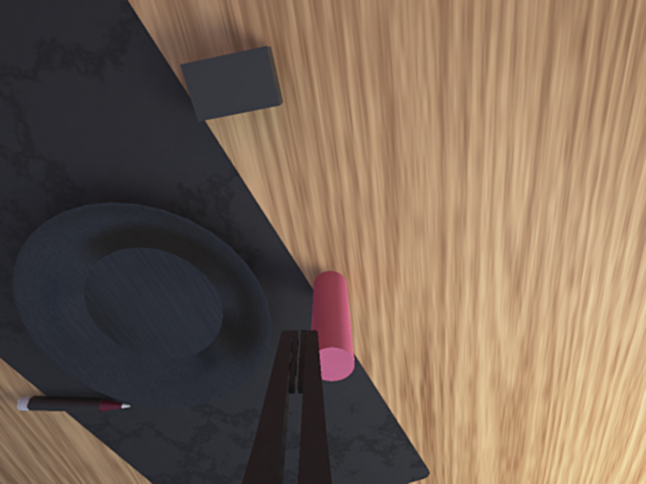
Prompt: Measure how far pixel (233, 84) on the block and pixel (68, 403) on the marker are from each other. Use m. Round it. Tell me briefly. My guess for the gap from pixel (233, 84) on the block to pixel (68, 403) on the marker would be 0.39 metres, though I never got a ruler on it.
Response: Around 0.34 metres, point to point.

